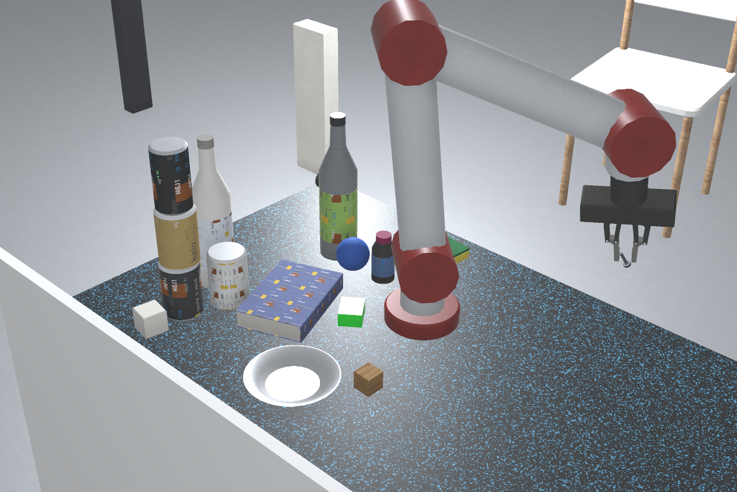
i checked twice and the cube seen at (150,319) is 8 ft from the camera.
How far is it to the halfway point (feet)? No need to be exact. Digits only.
4
